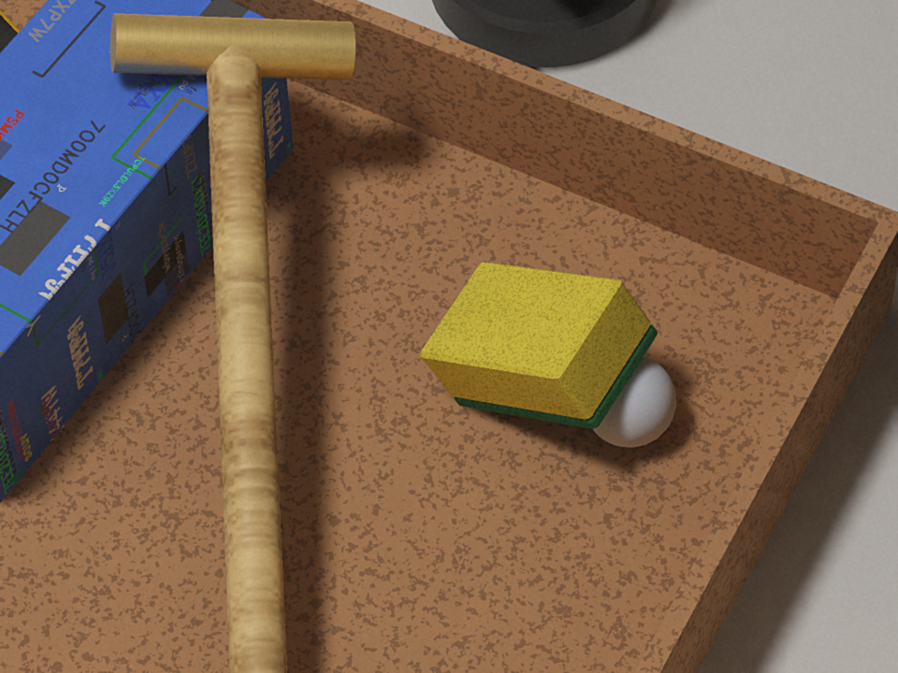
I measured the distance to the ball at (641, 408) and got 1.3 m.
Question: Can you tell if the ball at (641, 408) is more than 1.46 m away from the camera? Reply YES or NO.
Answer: NO.

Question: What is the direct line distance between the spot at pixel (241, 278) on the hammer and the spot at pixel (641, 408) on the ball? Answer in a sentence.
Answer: The spot at pixel (241, 278) on the hammer and the spot at pixel (641, 408) on the ball are 0.16 m apart.

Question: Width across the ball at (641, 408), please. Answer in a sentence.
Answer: The span of the ball at (641, 408) from edge to edge is 0.03 m.

